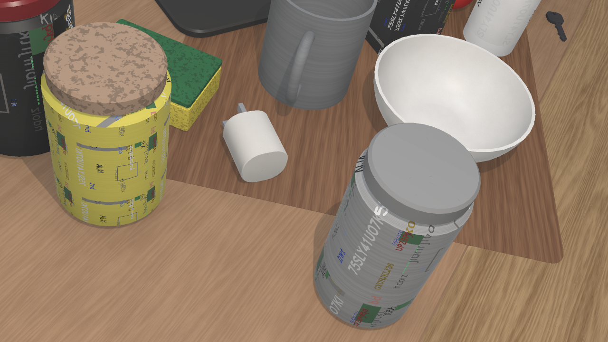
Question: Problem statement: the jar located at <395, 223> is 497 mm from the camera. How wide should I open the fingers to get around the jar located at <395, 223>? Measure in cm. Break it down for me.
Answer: Depth = 49.7 cm (given)
Edges: (344, 193), (441, 257)
Size in the image = √((441 - 344)² + (257 - 193)²) = 116 px
Focal length ≈ 650 px
True size = depth × size in the image / focal length = 49.7 × 116 / 650 = 8.9 cm
